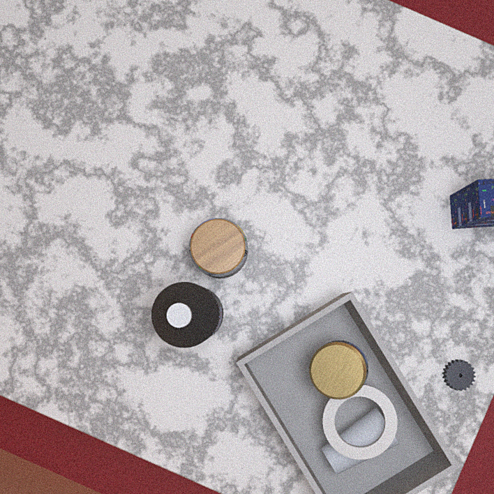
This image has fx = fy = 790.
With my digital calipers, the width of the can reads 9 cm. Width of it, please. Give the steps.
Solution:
Actual size = 9.0 cm (as stated)
So the width is 9.0 cm.
